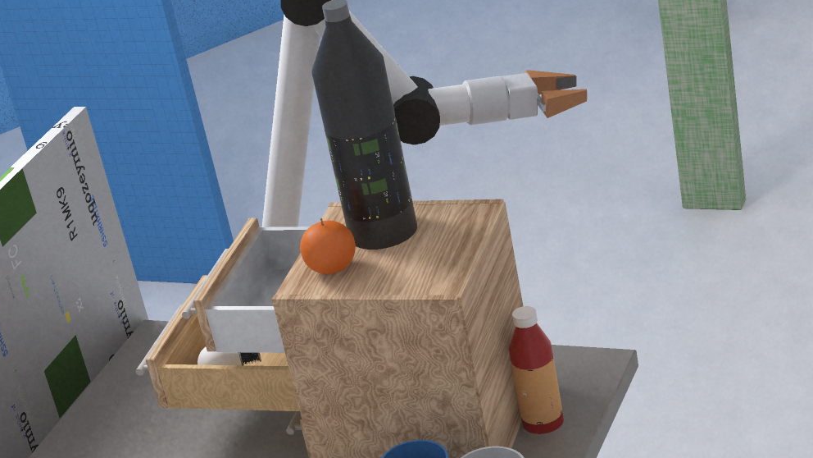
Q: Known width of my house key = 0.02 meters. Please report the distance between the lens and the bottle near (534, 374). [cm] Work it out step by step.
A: Actual size ≈ 5.2 cm
Edge pixels: (513, 373), (554, 366)
Apparent size = sqrt((554 - 513)^2 + (373 - 366)^2) = 42 px
Focal length ≈ 1860 px
Distance from the camera = focal length * actual size / apparent size = 1860 * 5.2 / 42 = 230.3 cm
